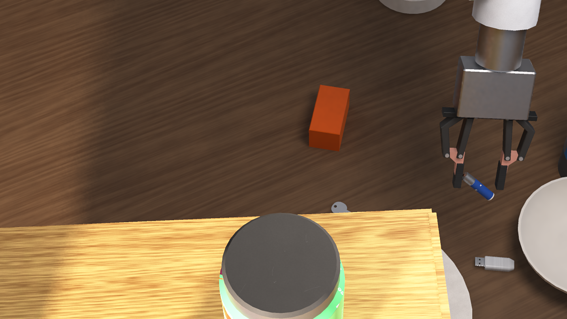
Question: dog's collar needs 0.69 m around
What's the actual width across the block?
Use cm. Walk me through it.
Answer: Distance: about 136.1 cm
Opposite edges: (312, 114), (345, 121)
Apparent span = sqrt((345 - 312)^2 + (121 - 114)^2) = 34 px
Focal length: about 1030 px
Physical span = distance * apparent span / focal length = 136.1 * 34 / 1030 = 4.5 cm
